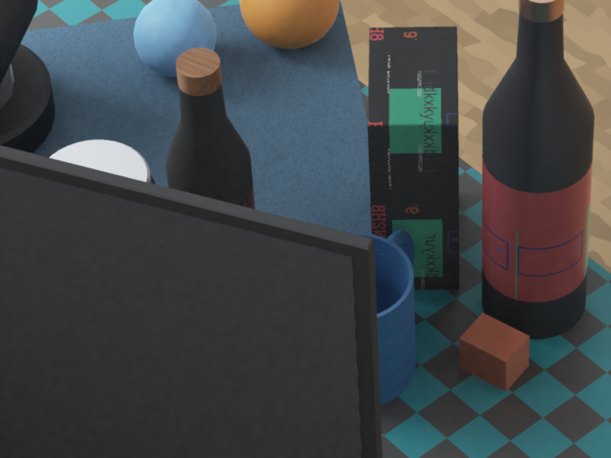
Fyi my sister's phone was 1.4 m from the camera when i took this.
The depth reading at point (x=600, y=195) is 2.81 m.
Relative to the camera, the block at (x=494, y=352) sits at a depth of 1.81 m.
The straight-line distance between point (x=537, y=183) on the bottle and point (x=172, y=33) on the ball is 0.4 m.
